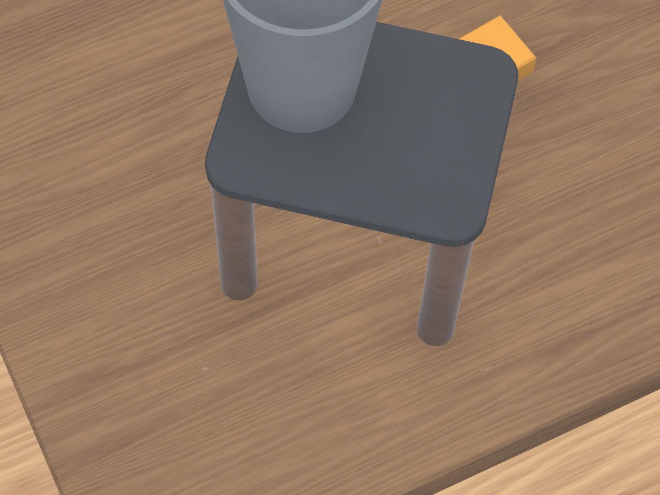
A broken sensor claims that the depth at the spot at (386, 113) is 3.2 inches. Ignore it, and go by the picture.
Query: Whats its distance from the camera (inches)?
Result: The camera sees the spot at (386, 113) at a depth of 28.2 inches.
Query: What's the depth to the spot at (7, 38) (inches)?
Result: Seen from the camera, the spot at (7, 38) lies at a depth of 34.3 inches.
